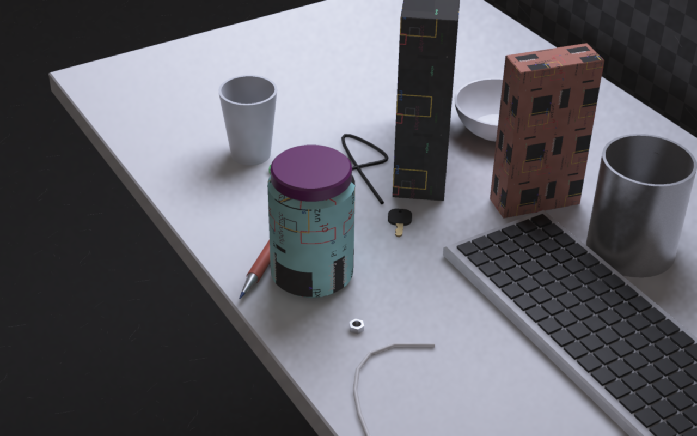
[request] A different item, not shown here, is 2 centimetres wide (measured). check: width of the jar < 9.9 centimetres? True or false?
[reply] true
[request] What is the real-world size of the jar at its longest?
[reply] 14.8 centimetres
